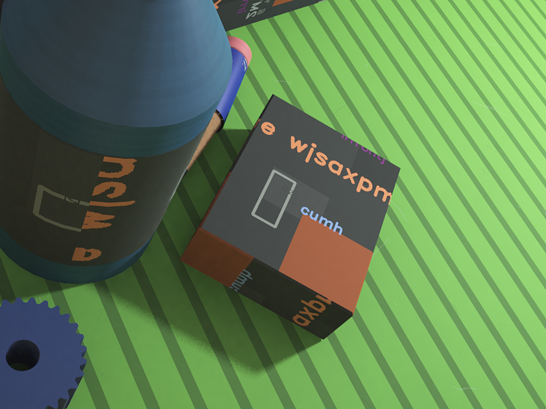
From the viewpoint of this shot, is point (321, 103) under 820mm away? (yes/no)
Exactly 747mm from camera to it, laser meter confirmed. Yes
